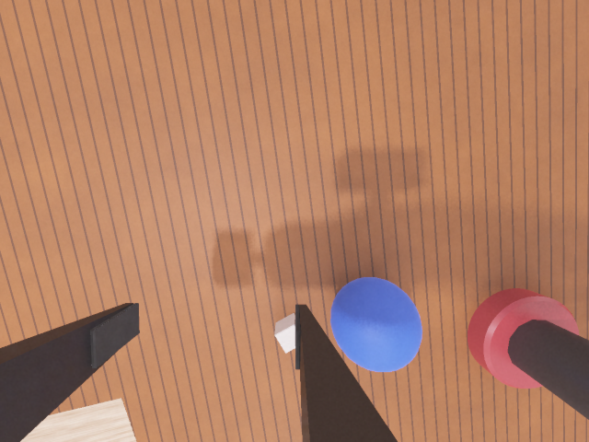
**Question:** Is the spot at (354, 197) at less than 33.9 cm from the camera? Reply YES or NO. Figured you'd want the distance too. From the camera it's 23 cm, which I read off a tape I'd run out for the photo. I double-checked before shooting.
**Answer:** YES

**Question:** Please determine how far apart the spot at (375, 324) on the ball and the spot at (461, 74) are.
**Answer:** 26.5 cm

